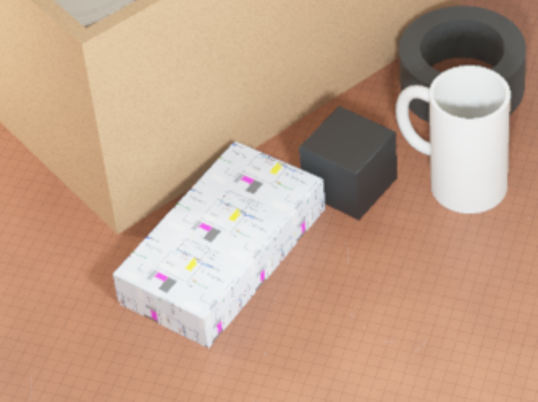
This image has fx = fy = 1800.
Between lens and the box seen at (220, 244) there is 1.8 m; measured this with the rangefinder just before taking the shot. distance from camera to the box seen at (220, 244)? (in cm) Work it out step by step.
Distance ≈ 180.0 cm (given)
So the depth is 180.0 cm.
